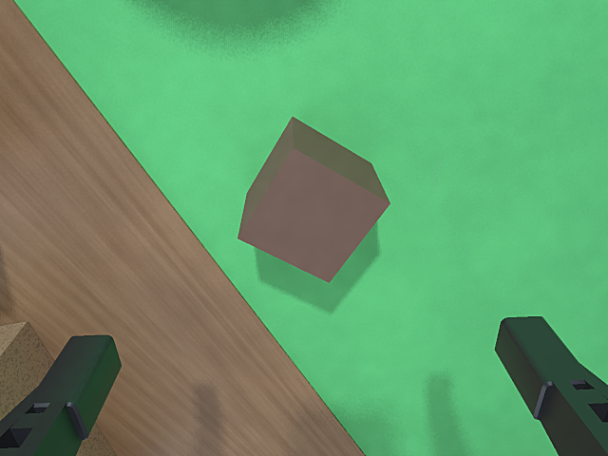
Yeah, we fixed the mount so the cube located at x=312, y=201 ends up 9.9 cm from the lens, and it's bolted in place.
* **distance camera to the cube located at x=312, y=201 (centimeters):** 9.9
